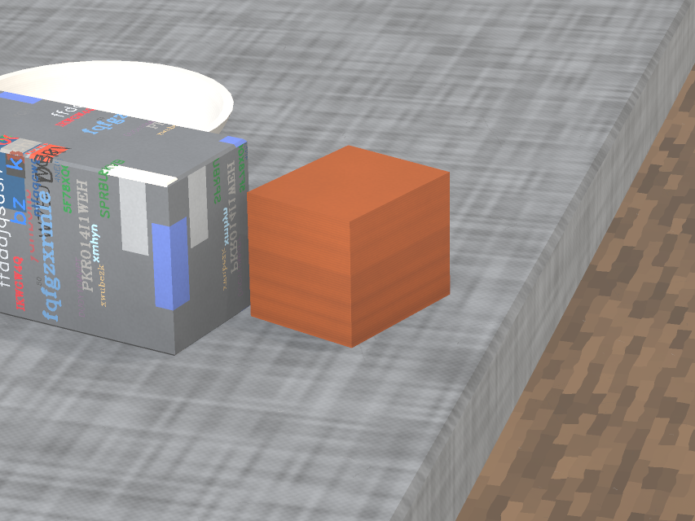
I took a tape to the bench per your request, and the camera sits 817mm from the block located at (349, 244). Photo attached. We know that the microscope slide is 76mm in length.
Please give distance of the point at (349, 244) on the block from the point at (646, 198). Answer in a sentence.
A string stretched from the point at (349, 244) on the block to the point at (646, 198) would measure 2917mm.

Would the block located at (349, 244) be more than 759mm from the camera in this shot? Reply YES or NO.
YES

